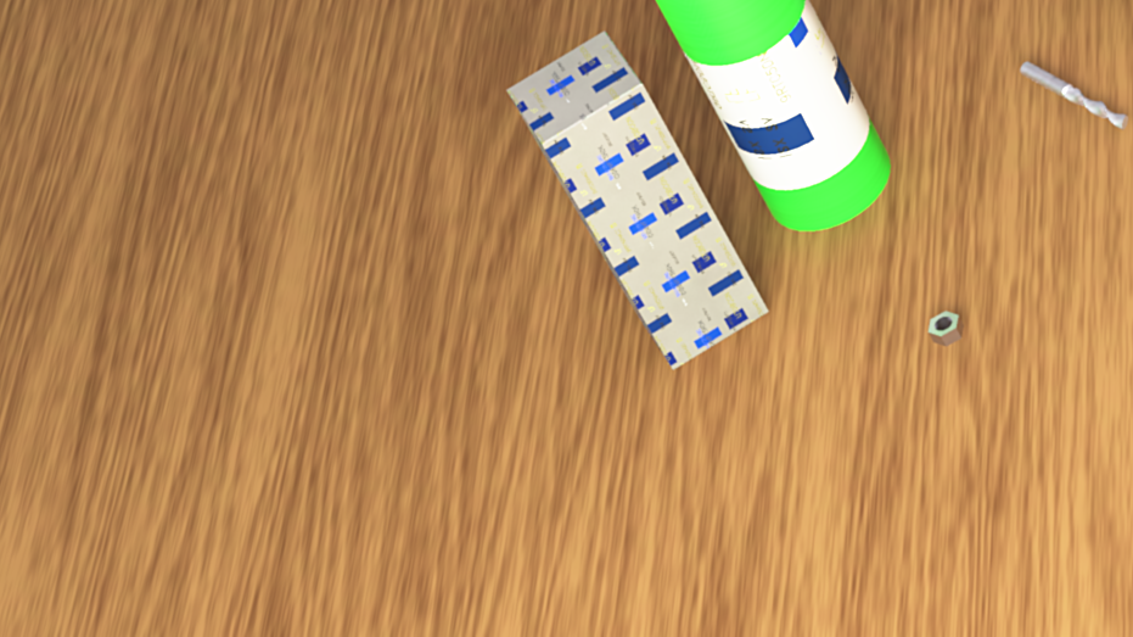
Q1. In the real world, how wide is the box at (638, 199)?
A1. 8 centimetres

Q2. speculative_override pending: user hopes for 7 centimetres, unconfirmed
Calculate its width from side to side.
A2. 8 centimetres

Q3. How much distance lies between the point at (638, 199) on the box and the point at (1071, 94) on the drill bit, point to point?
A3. 31 centimetres

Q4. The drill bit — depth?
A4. 298 centimetres

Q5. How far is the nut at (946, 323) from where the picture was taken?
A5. 287 centimetres

